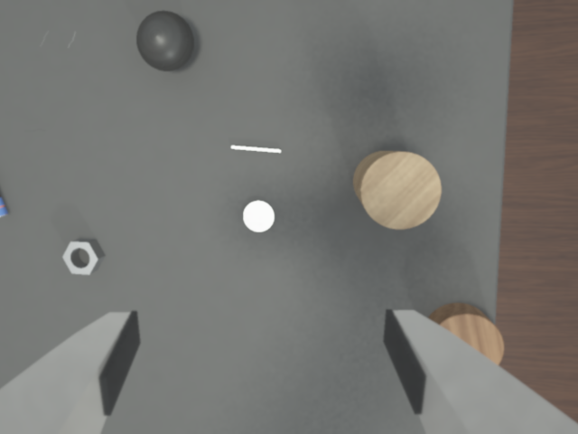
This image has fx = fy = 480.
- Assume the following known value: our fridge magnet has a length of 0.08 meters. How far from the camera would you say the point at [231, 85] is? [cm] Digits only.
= 34.8
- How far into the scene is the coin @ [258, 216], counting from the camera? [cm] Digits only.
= 35.8
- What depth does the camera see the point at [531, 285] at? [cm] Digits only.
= 116.1
